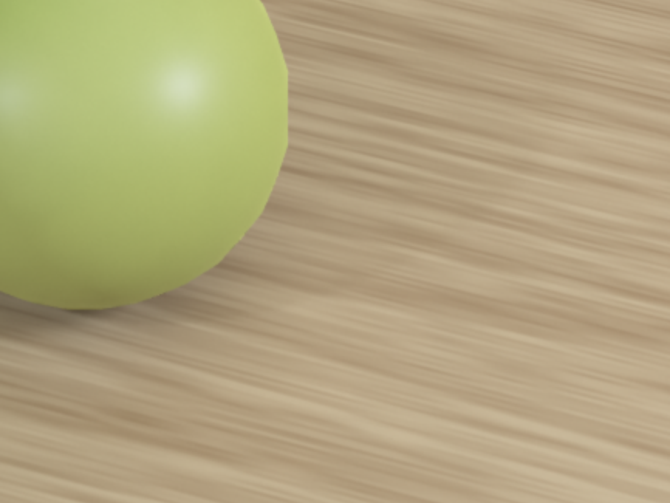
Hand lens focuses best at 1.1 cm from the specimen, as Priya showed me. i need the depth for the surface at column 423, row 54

66.5 cm

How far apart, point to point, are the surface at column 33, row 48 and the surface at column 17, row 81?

0.5 cm

